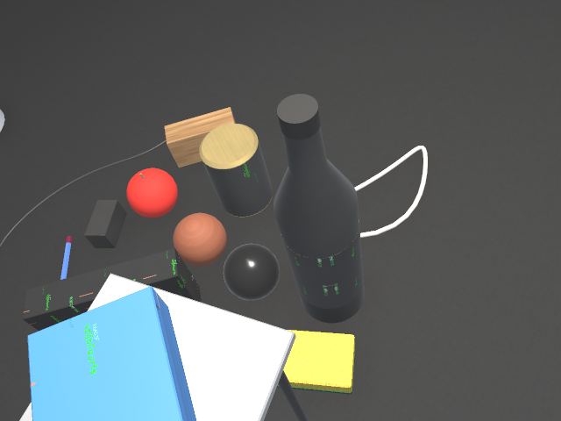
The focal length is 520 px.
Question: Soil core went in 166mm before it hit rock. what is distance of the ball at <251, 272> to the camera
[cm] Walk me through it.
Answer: True size ≈ 6.3 cm
Opposite edges: (223, 272), (279, 272)
Size in pixels = 279 - 223 = 56 px
Depth = focal length * true size / size in pixels = 520 * 6.3 / 56 = 58.5 cm
